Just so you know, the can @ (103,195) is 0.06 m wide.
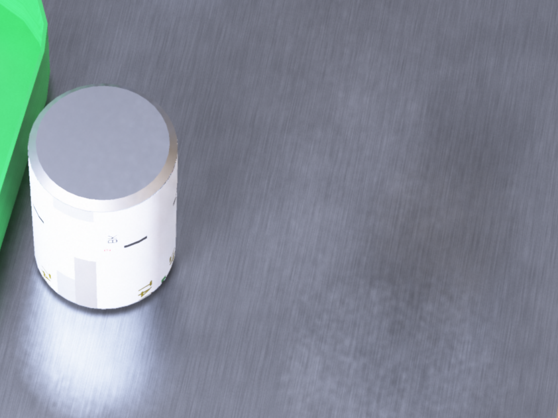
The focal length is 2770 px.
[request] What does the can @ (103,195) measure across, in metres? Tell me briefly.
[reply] Width-wise, the can @ (103,195) comes in at 0.06 m.
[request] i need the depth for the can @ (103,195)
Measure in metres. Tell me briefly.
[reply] The distance between the lens and the can @ (103,195) is 1.11 m.
